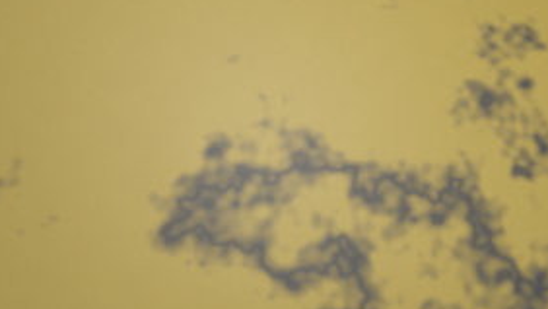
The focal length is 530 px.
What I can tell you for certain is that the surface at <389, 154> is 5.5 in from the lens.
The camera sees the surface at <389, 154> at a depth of 5.5 in.
